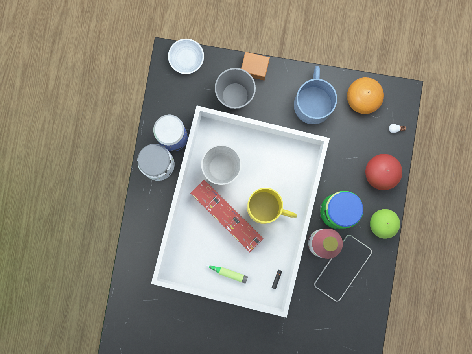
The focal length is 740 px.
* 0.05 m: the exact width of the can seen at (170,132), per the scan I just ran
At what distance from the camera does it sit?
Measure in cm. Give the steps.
True span = 5.0 cm (given)
Endpoints: (157, 139), (184, 126)
Apparent span = √((184 − 157)² + (139 − 126)²) = 30 px
Depth = focal length × true span ÷ apparent span = 740 × 5.0 ÷ 30 = 123.3 cm
